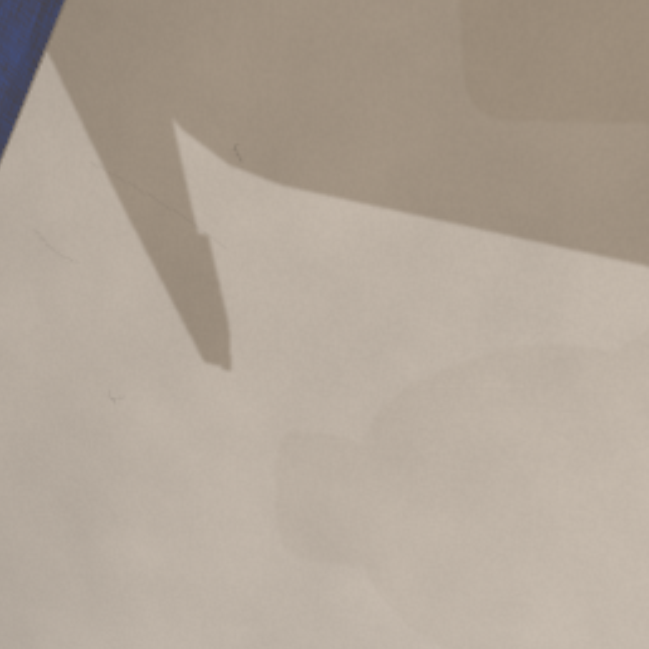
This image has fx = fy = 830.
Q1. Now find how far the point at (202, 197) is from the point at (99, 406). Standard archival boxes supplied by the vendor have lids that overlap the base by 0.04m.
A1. approx. 0.05m

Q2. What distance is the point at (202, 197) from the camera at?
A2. approx. 0.16m

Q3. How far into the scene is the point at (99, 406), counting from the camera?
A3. approx. 0.18m

